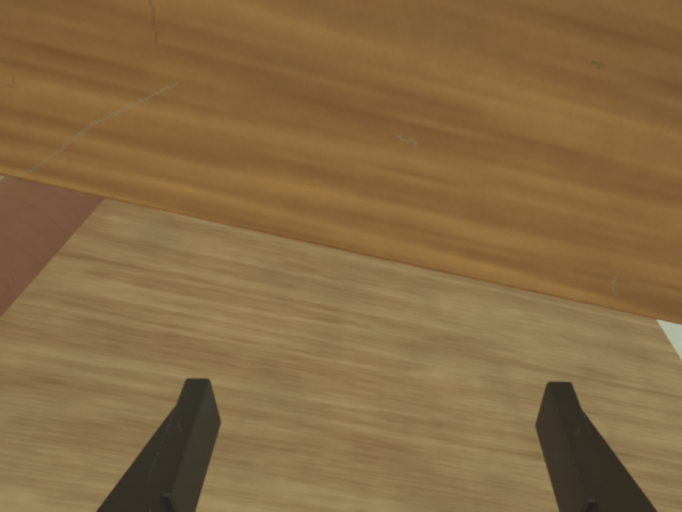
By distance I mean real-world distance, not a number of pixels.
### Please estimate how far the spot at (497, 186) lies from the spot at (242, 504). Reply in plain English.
Somewhere around 270 millimetres.

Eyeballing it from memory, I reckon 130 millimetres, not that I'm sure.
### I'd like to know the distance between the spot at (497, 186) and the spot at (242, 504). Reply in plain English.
approx 270 millimetres

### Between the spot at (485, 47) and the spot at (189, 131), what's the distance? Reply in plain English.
Around 58 millimetres, point to point.

